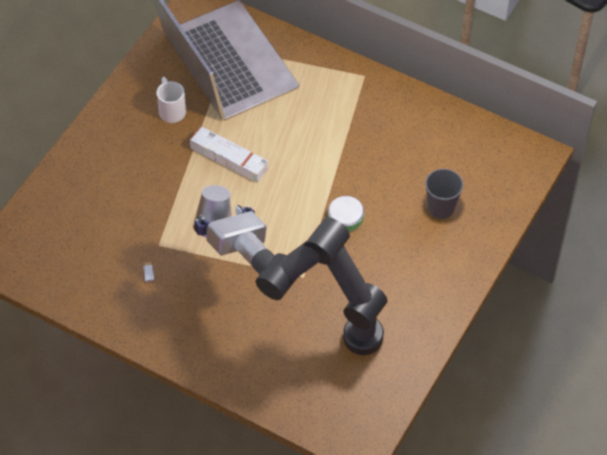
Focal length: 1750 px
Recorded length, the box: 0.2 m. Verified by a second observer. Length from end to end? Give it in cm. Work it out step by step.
Real span ≈ 20.0 cm (from the question)
So the length is 20.0 cm.
